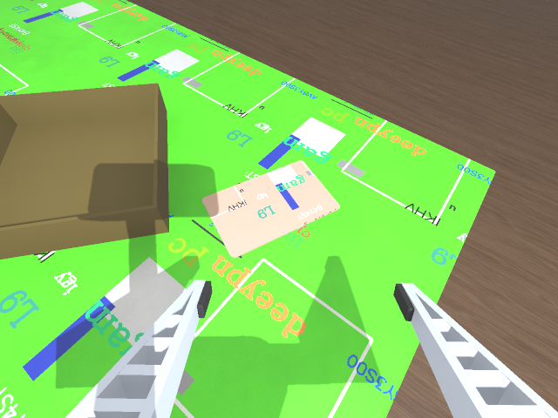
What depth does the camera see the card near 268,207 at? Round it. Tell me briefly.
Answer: Looks like 8 inches.
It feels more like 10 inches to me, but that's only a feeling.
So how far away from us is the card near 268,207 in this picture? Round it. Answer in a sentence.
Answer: The camera is 8 inches from the card near 268,207.
